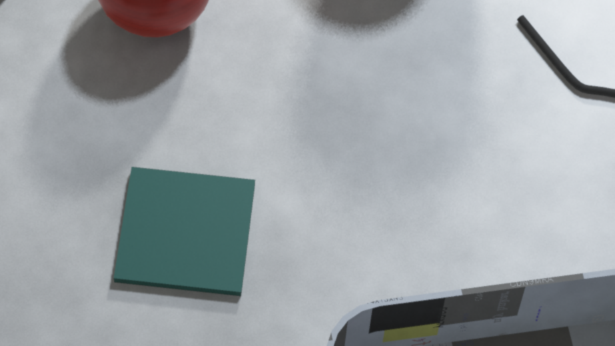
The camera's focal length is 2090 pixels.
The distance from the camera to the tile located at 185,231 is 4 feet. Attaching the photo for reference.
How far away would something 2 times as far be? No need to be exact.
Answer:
8 feet
